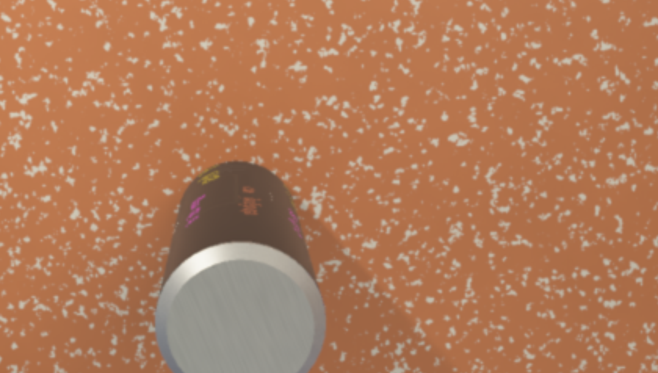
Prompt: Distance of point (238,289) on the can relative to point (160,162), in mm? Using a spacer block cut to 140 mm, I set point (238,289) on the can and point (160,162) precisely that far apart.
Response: 140 mm.

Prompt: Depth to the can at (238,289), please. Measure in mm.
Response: 262 mm.

